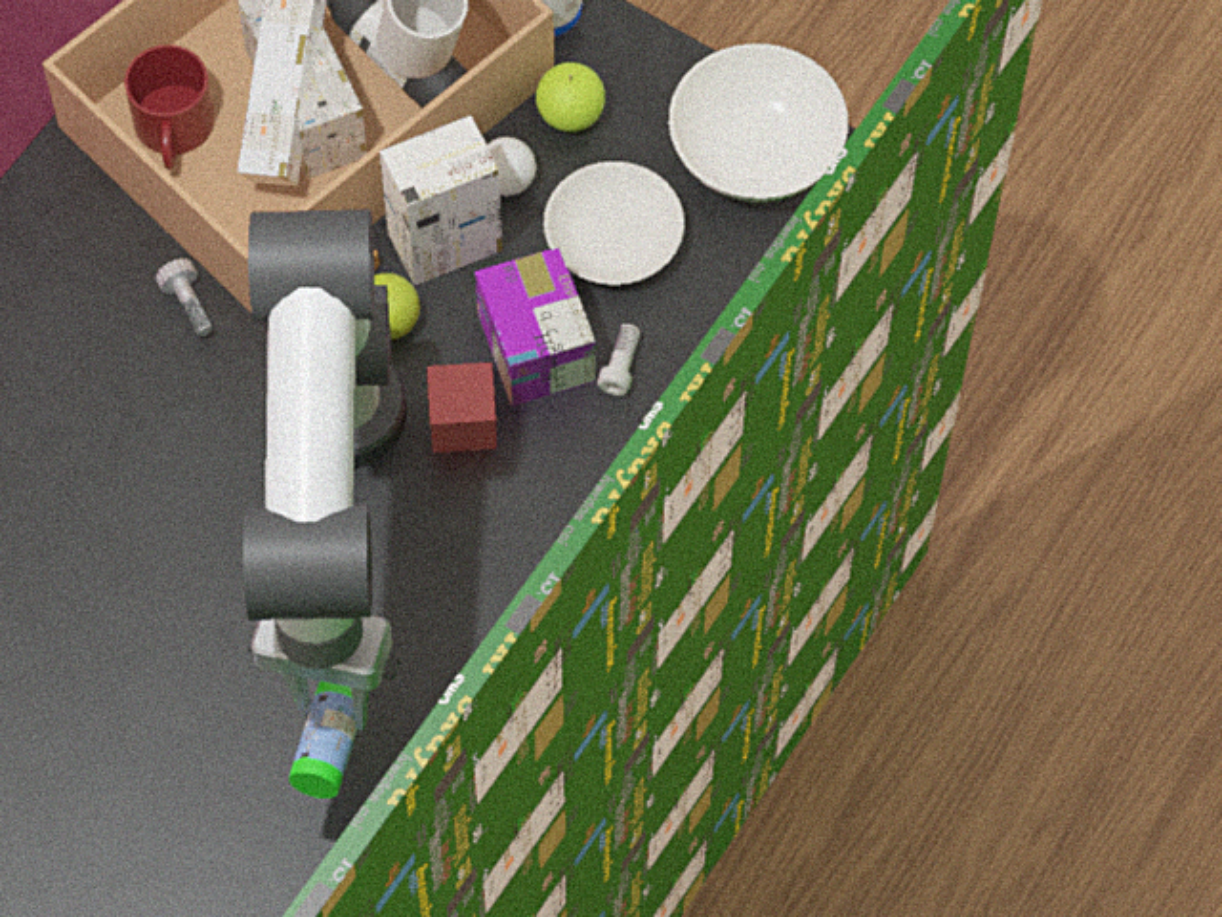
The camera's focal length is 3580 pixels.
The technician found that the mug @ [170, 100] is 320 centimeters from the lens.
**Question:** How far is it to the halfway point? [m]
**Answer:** 1.6 m

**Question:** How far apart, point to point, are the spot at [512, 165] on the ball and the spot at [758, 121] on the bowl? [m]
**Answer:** 0.23 m

